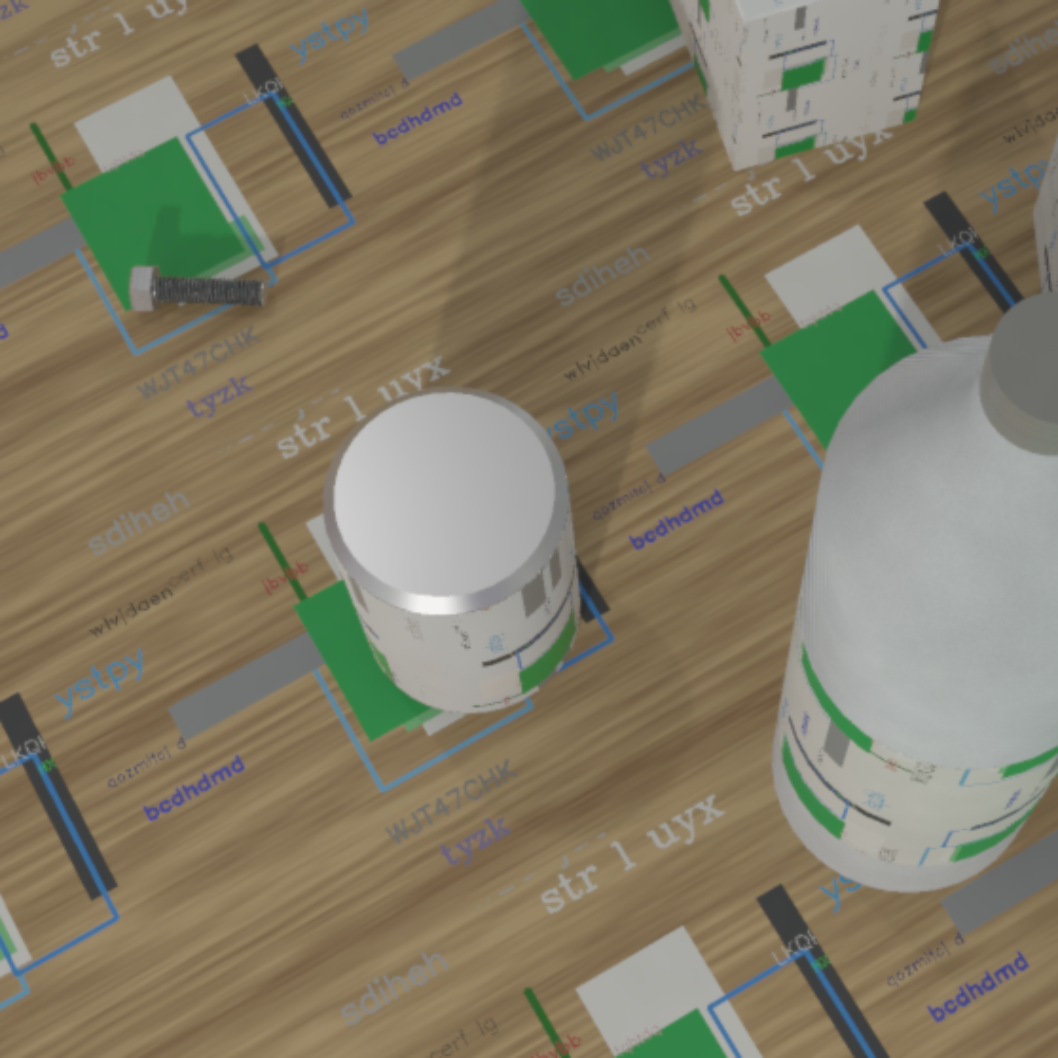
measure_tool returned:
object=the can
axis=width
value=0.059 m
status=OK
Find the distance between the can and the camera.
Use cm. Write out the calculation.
Physical span = 5.9 cm, as given
Edges: (349, 592), (570, 505)
Span in pixels = √((570 − 349)² + (592 − 505)²) = 238 px
Focal length ≈ 2190 px
Distance from the camera = focal length × physical span ÷ span in pixels = 2190 × 5.9 ÷ 238 = 54.3 cm
